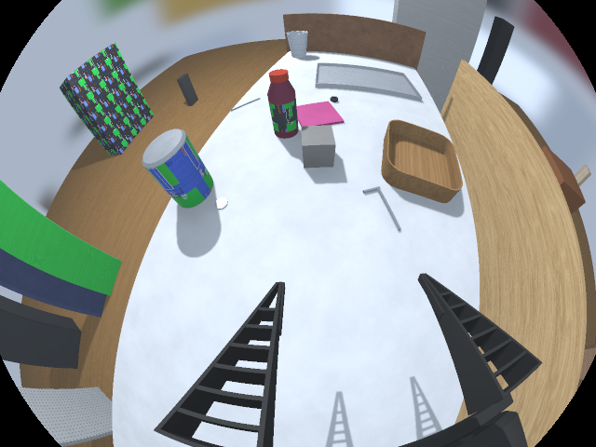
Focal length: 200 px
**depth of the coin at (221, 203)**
29.4 centimeters from the camera.

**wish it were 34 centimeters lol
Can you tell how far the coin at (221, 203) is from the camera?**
29.4 centimeters, roughly.

